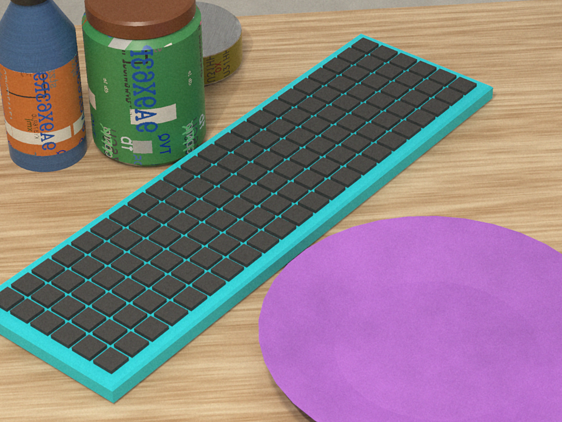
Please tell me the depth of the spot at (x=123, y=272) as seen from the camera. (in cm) 108.2 centimetres
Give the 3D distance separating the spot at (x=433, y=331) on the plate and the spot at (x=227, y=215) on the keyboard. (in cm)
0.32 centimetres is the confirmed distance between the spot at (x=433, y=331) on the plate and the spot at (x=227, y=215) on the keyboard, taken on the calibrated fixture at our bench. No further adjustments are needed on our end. It looks closer to 17.5 centimetres, so I'd double-check that 0.32 centimetres.
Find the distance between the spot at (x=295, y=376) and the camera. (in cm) 99.9 centimetres
